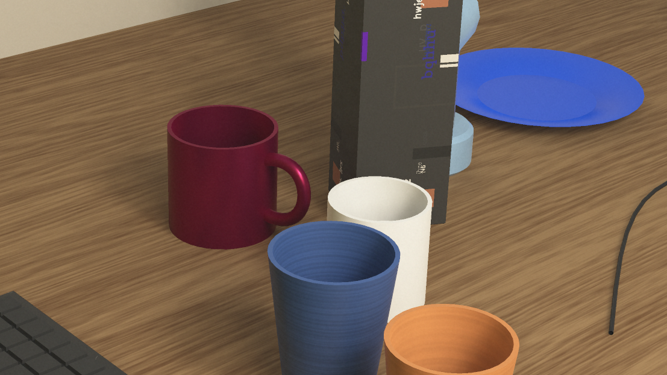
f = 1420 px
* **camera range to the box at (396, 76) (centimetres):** 102.3
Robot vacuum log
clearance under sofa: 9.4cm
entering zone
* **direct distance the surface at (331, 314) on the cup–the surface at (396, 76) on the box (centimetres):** 26.5
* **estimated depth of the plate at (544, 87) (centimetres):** 133.9
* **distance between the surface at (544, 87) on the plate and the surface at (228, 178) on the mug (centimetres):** 43.3
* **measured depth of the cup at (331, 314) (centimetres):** 81.2
